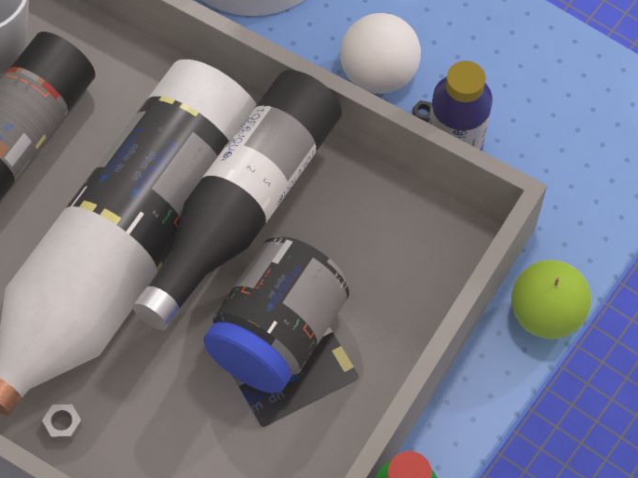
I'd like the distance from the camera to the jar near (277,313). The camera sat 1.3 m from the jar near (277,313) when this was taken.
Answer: 1.3 m.
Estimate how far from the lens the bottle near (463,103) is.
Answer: 1.37 m.
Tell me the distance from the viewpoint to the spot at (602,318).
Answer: 2.03 m.
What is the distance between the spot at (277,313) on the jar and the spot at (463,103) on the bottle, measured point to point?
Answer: 0.21 m.
